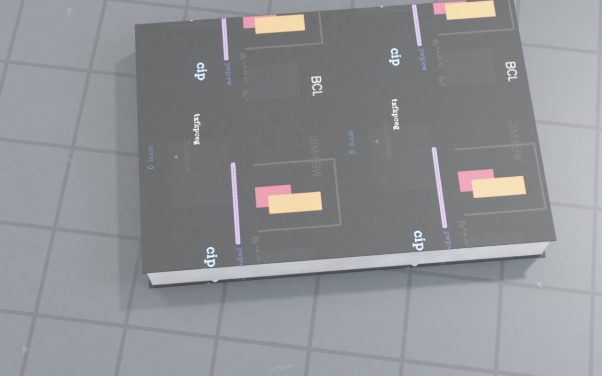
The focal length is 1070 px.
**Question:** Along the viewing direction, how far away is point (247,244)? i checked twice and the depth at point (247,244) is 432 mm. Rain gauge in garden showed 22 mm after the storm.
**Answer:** 432 mm

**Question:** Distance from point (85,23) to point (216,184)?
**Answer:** approximately 112 mm

